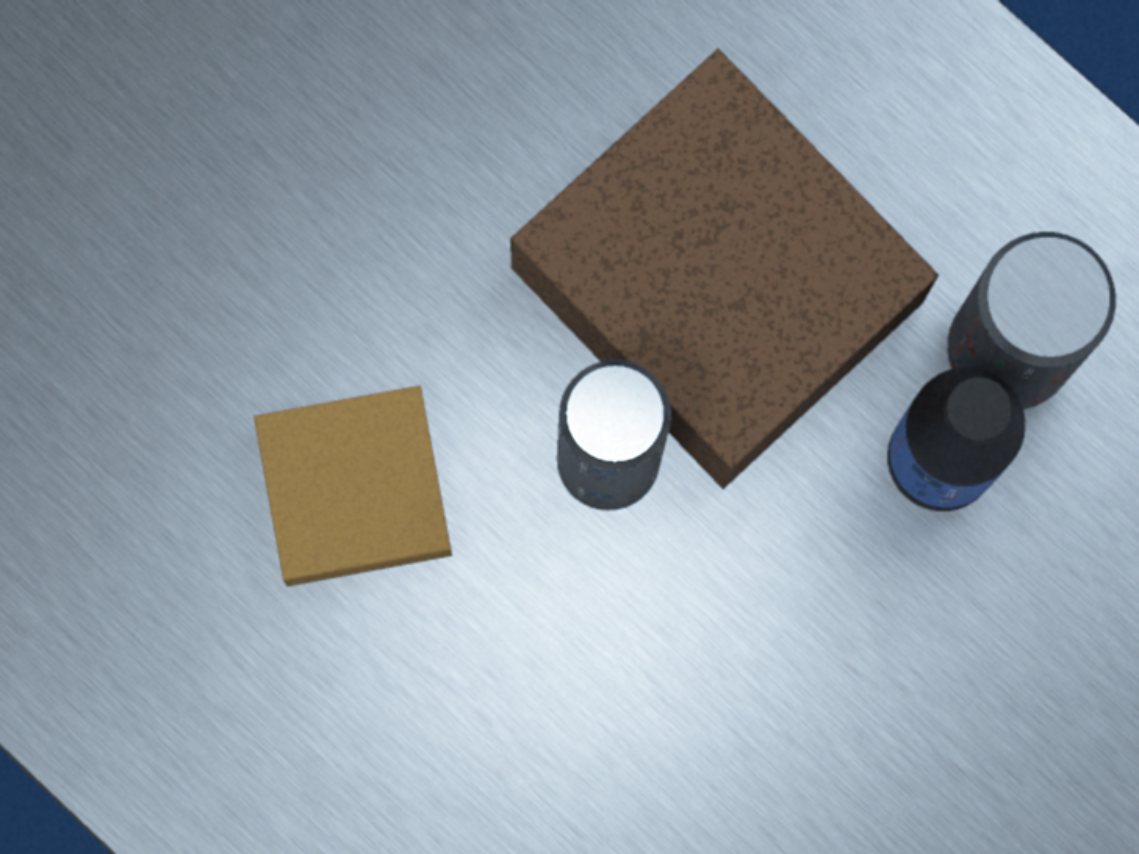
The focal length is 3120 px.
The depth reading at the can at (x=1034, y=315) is 1.49 m.
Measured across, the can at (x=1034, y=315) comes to 0.06 m.
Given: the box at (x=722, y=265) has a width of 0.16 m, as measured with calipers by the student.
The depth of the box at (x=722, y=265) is 1.52 m.
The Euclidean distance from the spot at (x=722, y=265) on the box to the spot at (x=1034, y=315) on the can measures 0.16 m.
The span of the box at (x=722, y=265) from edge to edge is 0.16 m.
